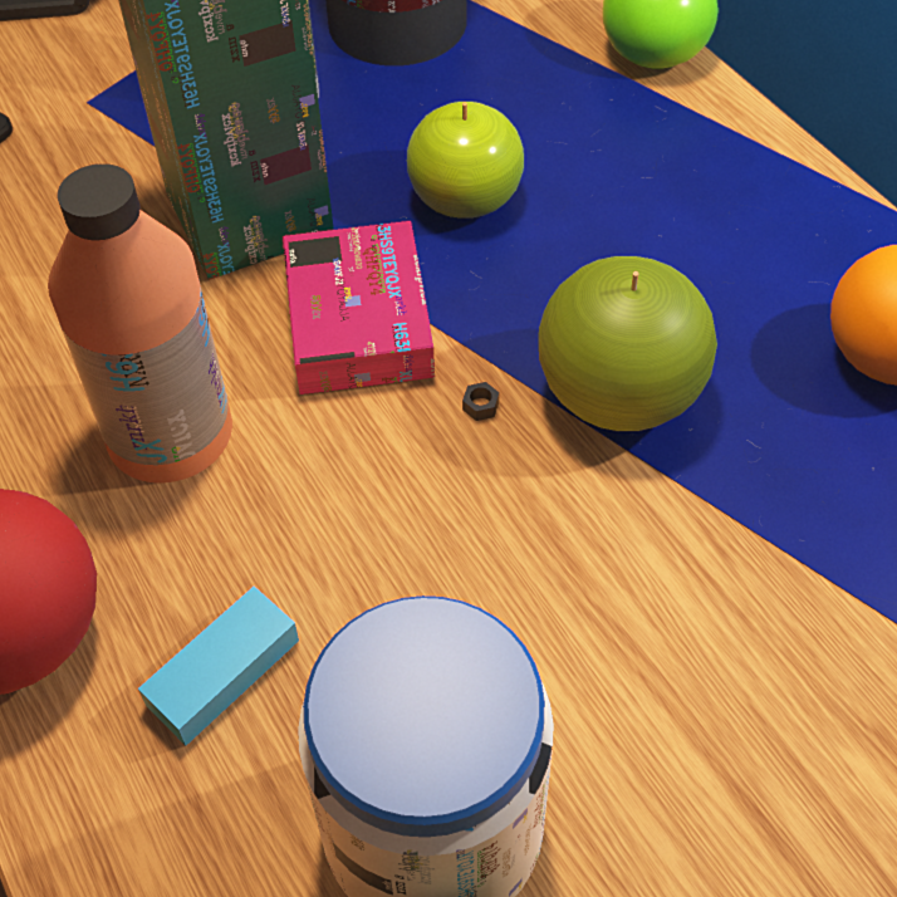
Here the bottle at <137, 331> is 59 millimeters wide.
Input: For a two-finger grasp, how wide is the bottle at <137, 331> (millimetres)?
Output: 59 millimeters.
